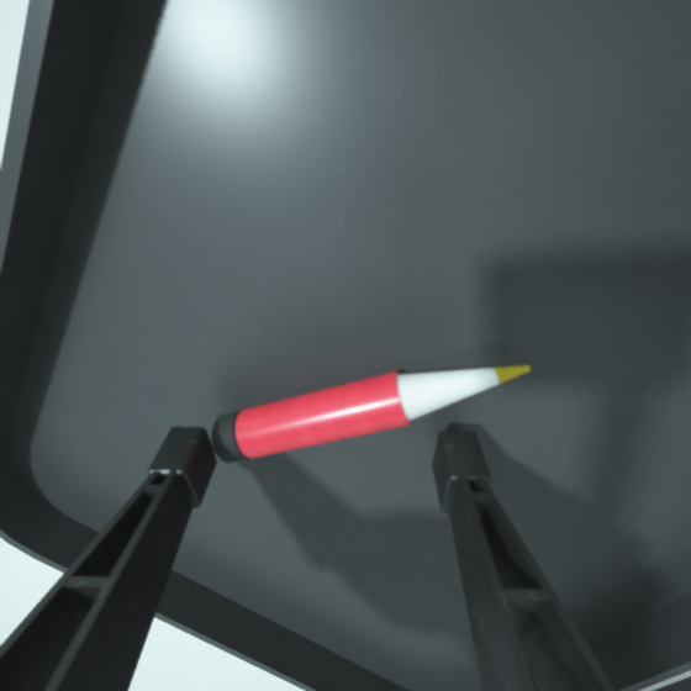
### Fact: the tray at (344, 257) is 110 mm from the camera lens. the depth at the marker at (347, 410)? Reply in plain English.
113 mm from the camera.

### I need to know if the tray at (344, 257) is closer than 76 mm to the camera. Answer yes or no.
No

